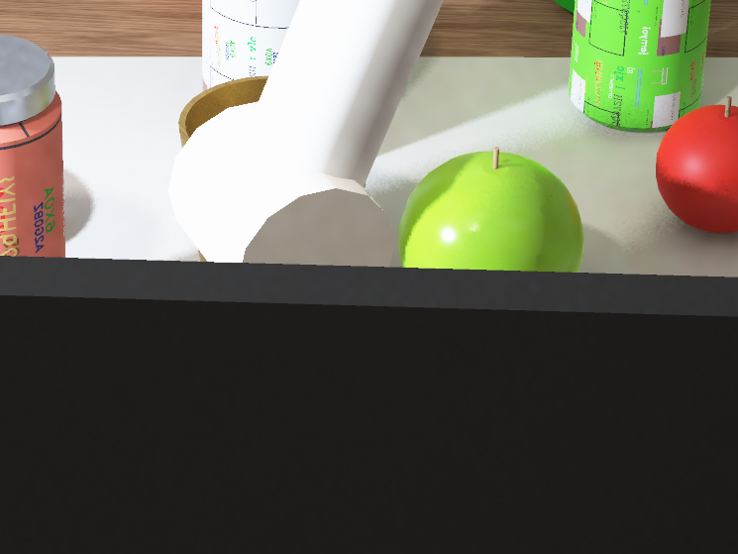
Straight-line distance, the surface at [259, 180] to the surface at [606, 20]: 0.403 m.
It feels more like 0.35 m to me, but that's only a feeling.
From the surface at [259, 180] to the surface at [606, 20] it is 0.403 m.
